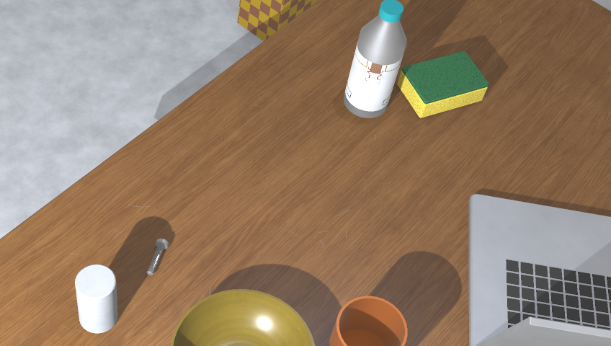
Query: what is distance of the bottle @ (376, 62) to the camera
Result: about 1231 mm
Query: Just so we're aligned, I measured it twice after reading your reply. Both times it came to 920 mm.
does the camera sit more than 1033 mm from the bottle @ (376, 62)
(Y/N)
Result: N
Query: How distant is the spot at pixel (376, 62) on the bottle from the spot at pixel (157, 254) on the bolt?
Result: about 287 mm
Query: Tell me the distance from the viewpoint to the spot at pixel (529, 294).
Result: about 868 mm
